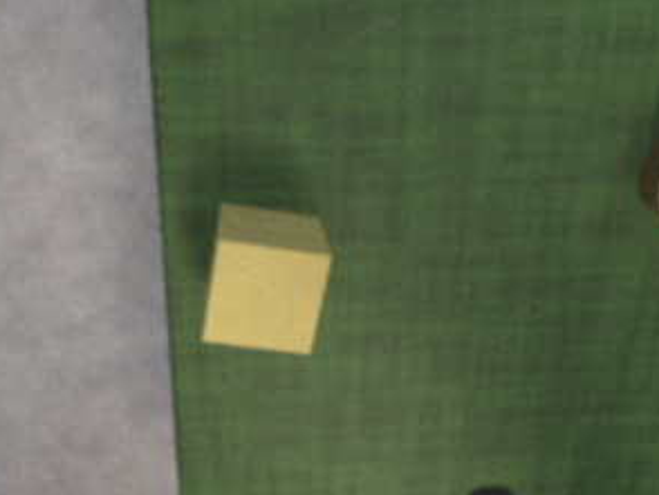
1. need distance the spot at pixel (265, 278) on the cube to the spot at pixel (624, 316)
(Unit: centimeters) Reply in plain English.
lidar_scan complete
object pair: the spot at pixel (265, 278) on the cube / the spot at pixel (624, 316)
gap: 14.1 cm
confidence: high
The vector from the spot at pixel (265, 278) on the cube to the spot at pixel (624, 316) has a length of 14.1 cm.
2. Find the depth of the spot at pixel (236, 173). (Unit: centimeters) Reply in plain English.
The camera depth at the spot at pixel (236, 173) is 22.4 cm.
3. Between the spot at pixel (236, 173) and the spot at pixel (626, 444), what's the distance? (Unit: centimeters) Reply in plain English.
The vector from the spot at pixel (236, 173) to the spot at pixel (626, 444) has a length of 19 cm.
